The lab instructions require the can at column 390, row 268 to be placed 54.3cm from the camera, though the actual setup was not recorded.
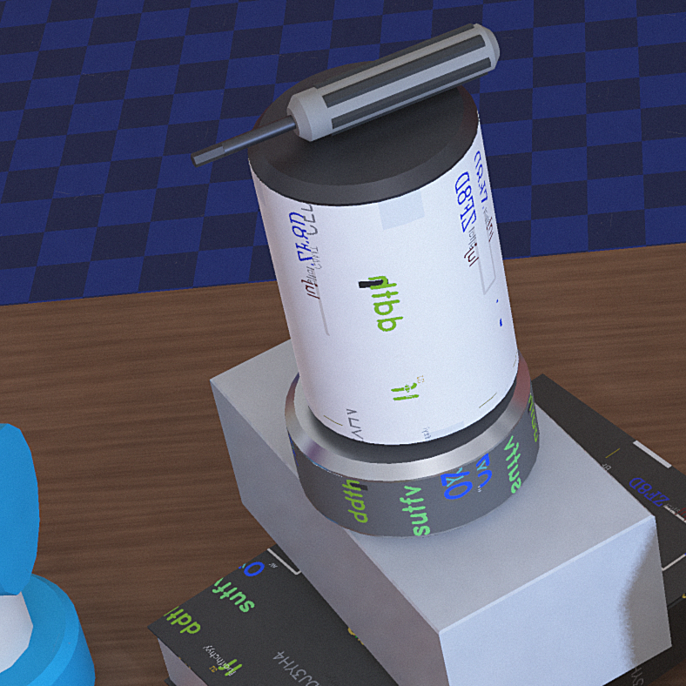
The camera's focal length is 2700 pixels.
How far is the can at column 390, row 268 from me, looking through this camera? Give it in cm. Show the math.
Physical span: about 7.3 cm
Edge pixels: (282, 302), (500, 251)
Span in the image = sqrt((500 - 282)^2 + (302 - 251)^2) = 224 px
Distance from the camera = focal length * physical span / span in the image = 2700 * 7.3 / 224 = 88.0 cm
